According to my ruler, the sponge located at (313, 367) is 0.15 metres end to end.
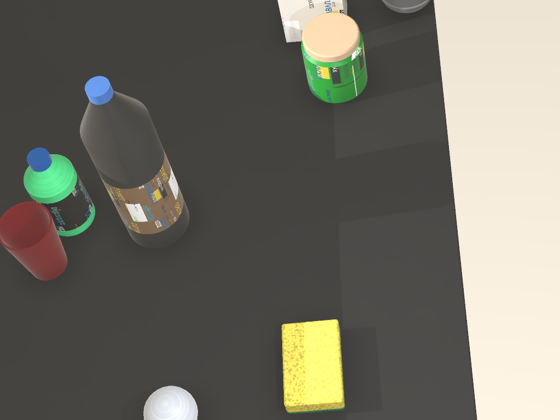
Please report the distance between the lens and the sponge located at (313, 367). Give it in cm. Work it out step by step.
Actual span: about 15.0 cm, as given
Edge pixels: (309, 321), (315, 412)
Span in the image = sqrt((315 - 309)^2 + (412 - 321)^2) = 91 px
Focal length: about 1160 px
Depth = focal length * actual span / span in the image = 1160 * 15.0 / 91 = 191.2 cm
